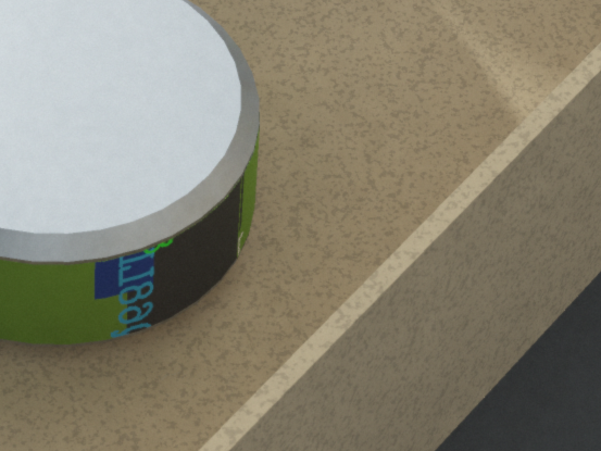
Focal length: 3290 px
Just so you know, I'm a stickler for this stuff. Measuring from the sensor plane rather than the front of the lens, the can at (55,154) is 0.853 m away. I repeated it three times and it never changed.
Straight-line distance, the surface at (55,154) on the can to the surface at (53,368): 0.057 m.
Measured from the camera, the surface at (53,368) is 0.863 m away.
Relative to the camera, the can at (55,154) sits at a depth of 0.853 m.
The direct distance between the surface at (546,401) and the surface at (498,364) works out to 0.017 m.
